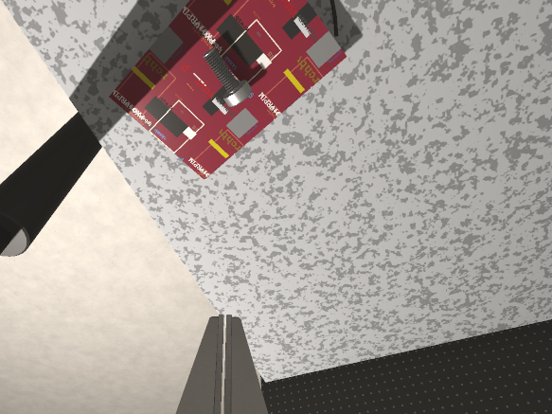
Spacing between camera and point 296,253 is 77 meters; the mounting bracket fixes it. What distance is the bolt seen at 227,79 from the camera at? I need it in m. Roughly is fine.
0.35 meters
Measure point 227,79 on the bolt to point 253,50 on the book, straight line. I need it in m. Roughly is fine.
0.04 meters
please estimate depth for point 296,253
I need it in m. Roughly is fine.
77 meters can't be right. It looks like about 0.56 meters.
